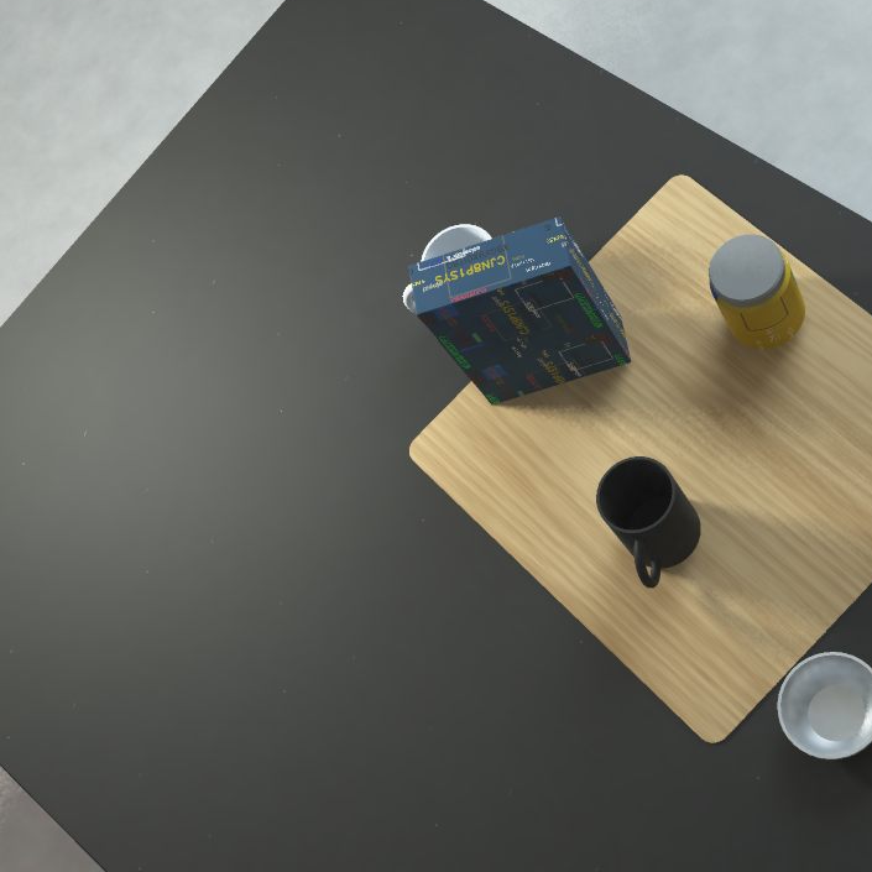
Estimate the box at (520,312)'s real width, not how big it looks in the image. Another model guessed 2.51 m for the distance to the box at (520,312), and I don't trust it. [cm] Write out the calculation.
Depth ~ 182.4 cm
Endpoints: (438, 340), (603, 287)
Apparent size = sqrt((603 - 438)**2 + (340 - 287)**2) = 173 px
Focal length ~ 1820 px
Actual size = depth * apparent size / focal length = 182.4 * 173 / 1820 = 17.3 cm
